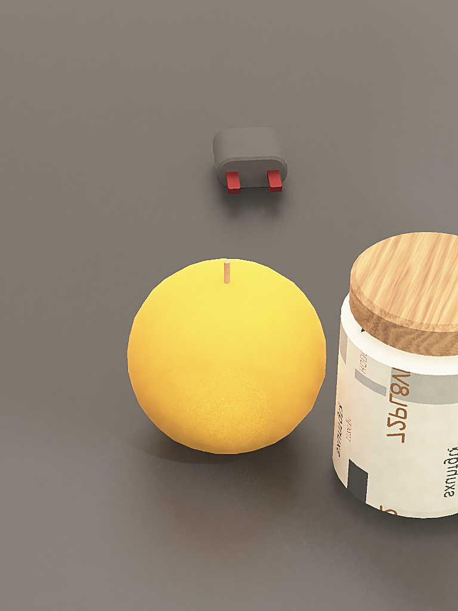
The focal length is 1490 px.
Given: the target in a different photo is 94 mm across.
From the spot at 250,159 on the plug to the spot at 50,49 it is 203 mm.
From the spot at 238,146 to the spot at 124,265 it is 102 mm.
